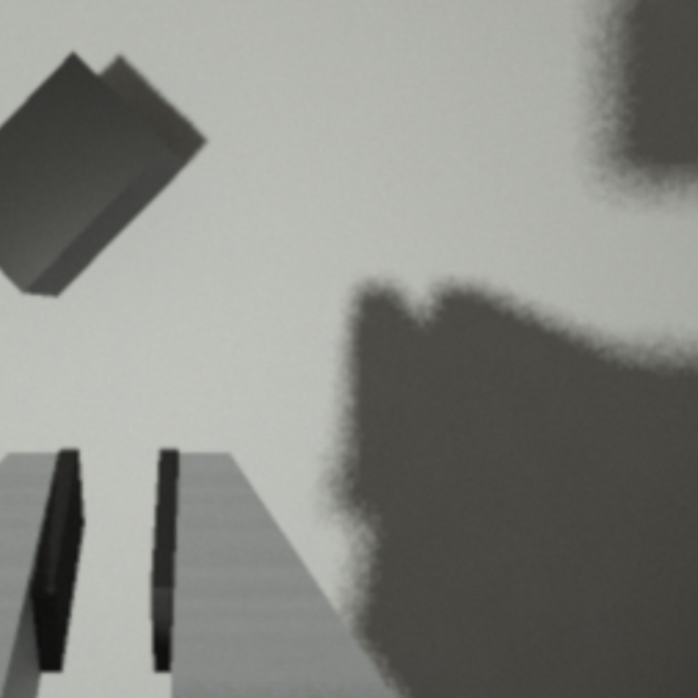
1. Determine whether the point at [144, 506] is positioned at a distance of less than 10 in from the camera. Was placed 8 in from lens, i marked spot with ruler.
yep
